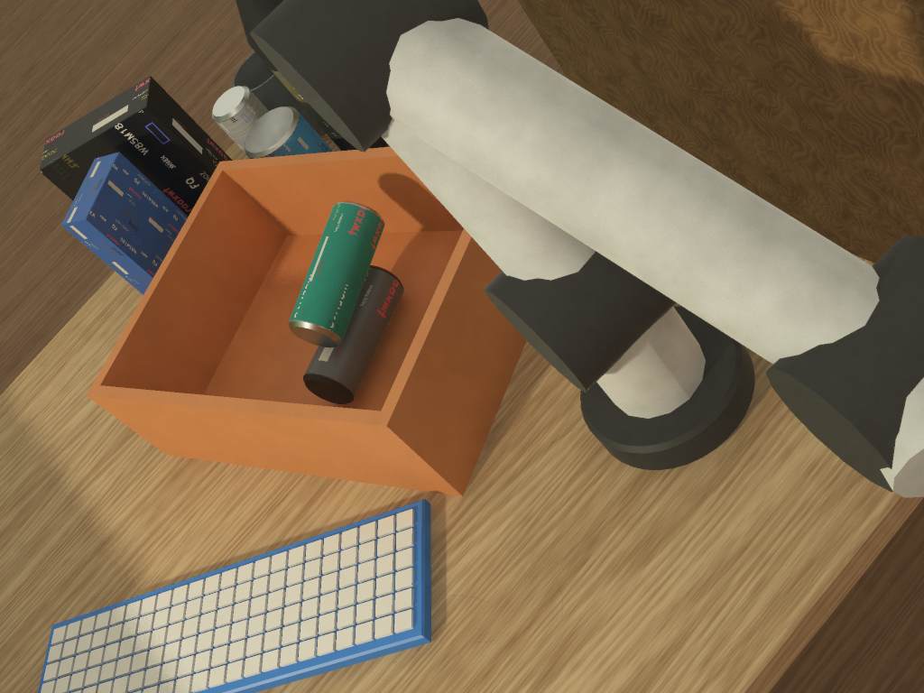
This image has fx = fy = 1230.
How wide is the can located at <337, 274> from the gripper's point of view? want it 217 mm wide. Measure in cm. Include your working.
Depth ~ 115.7 cm
Edges: (311, 264), (362, 283)
Span in the image = sqrt((362 - 311)**2 + (283 - 264)**2) = 54 px
Real span = depth * span in the image / focal length = 115.7 * 54 / 1230 = 5.1 cm
